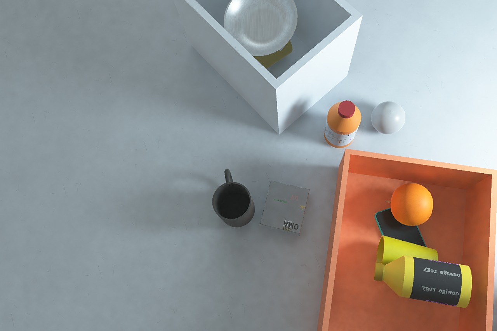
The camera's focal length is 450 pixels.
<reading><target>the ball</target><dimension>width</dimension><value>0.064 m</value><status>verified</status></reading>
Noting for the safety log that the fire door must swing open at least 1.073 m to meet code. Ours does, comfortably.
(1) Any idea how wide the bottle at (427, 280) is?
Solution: 0.067 m
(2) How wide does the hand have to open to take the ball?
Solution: 0.064 m
